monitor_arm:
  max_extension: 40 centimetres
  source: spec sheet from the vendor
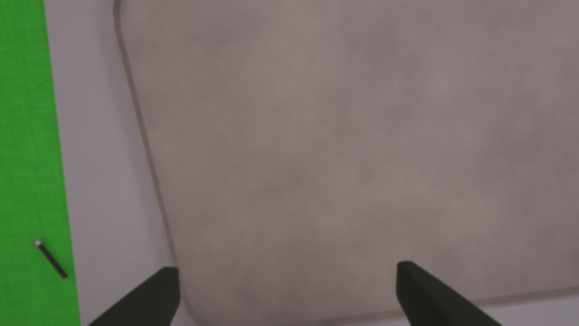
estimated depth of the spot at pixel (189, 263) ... 23 centimetres
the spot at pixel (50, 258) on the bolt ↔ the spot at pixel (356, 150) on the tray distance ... 20.9 centimetres
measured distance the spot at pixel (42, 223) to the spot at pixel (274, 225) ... 15.1 centimetres
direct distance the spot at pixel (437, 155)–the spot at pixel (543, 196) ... 7.3 centimetres
